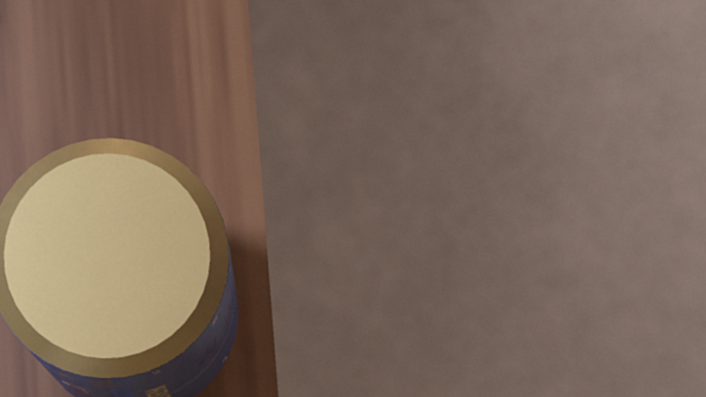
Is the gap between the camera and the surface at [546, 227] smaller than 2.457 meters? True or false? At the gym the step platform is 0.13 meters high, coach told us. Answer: true
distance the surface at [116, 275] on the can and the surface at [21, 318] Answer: ~0.023 meters
